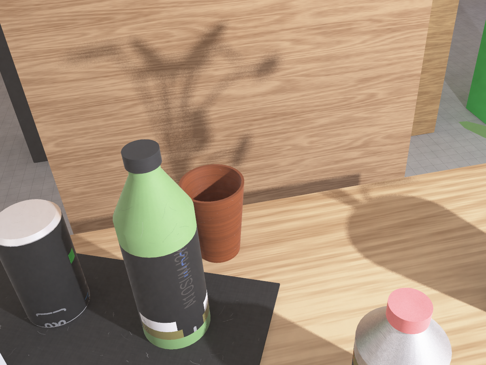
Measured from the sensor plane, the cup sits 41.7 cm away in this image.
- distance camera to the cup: 41.7 cm
